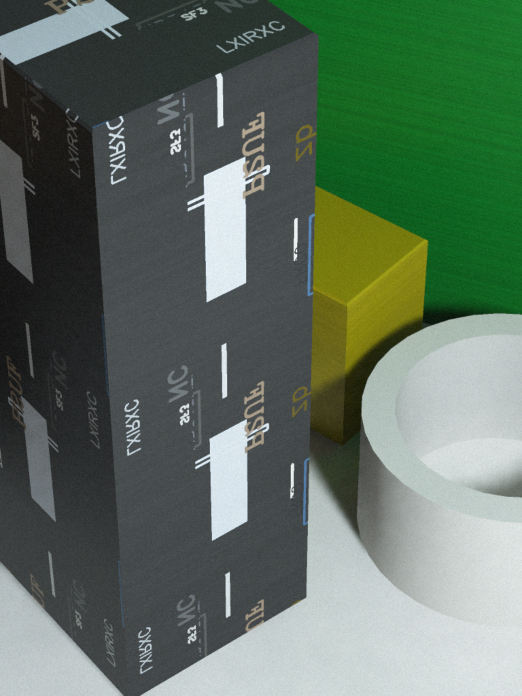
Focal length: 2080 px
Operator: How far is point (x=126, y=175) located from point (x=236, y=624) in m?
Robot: 0.193 m.
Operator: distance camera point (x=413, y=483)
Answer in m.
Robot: 0.643 m.
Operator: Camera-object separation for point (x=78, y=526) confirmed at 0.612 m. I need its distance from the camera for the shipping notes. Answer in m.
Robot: 0.612 m.
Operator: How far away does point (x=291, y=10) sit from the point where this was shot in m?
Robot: 0.707 m.
